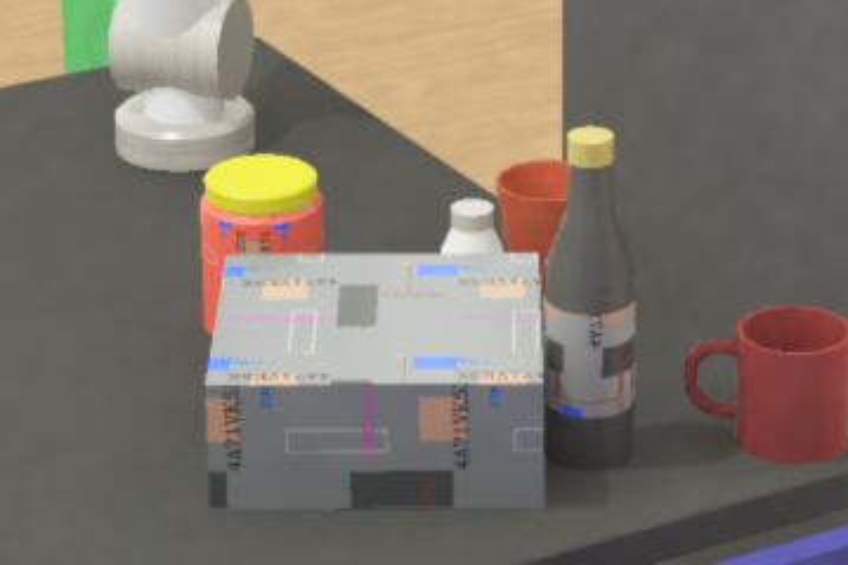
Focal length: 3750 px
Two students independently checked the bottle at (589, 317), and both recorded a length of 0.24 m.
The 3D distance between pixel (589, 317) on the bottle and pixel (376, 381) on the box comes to 0.15 m.
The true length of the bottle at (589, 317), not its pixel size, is 0.24 m.
